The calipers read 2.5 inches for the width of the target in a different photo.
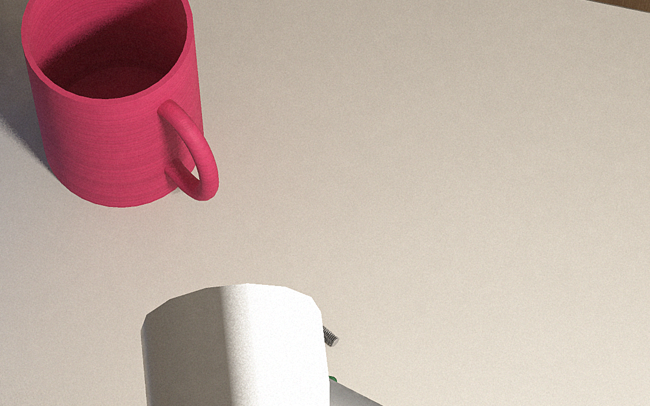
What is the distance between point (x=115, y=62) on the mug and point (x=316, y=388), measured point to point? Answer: roughly 19.6 inches
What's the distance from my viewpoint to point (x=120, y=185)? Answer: roughly 56.3 inches
